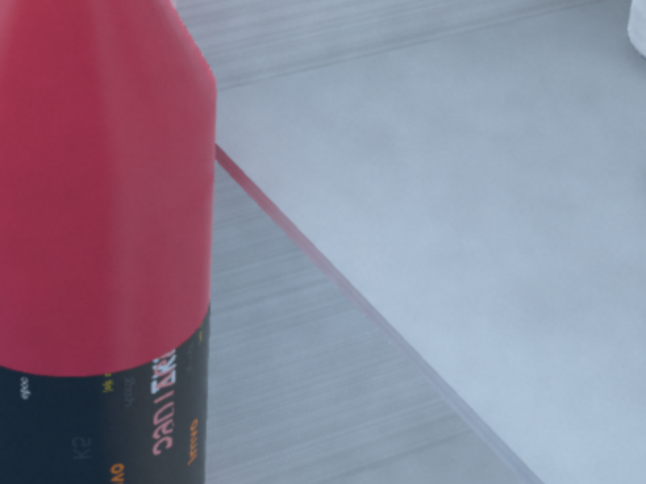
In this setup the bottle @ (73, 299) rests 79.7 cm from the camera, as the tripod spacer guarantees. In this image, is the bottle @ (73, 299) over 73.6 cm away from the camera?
yes

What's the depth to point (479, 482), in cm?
That's 106.5 cm.

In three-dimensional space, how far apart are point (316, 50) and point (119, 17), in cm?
Straight line: 15.7 cm.

